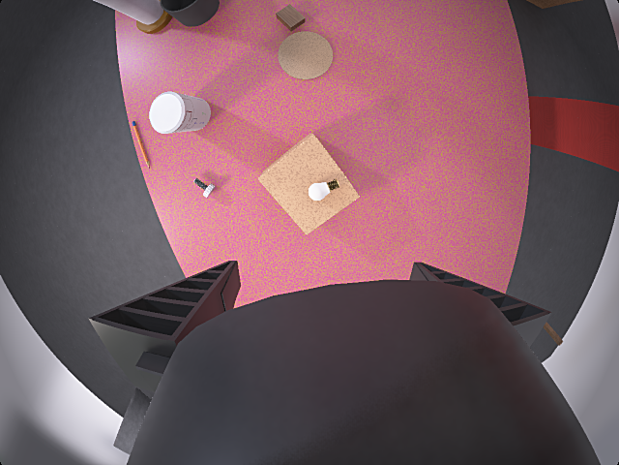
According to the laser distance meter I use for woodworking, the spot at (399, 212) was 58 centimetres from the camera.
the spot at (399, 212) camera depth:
58 centimetres
